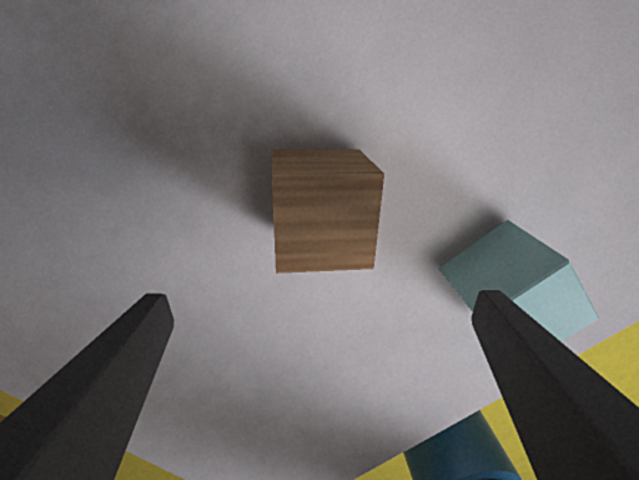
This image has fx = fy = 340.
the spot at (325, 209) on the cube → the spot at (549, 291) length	111mm.
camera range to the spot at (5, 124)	139mm.
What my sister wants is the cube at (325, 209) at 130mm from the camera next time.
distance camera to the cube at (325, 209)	128mm.
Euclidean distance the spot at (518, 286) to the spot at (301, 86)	132mm.
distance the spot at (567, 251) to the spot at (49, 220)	278mm.
